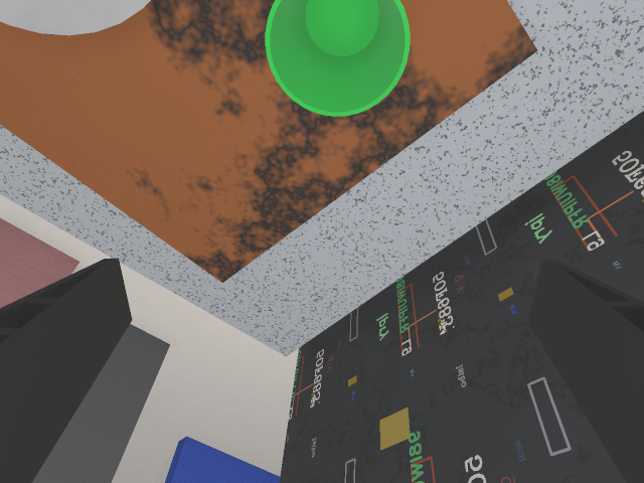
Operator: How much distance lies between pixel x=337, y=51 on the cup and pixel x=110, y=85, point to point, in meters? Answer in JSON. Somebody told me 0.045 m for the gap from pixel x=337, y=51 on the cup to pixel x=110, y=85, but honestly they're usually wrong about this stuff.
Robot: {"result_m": 0.203}
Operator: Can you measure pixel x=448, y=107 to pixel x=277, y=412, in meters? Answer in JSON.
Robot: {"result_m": 2.291}
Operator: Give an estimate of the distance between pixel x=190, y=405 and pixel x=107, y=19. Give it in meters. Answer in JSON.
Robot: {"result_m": 2.398}
